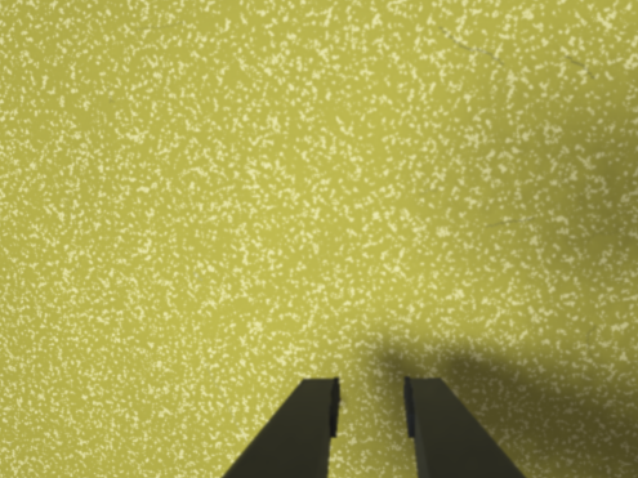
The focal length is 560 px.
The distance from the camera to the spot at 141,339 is 0.18 m.
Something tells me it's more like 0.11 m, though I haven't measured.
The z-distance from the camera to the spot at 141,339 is 0.18 m.
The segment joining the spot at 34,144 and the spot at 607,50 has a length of 0.17 m.
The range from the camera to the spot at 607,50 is 0.13 m.
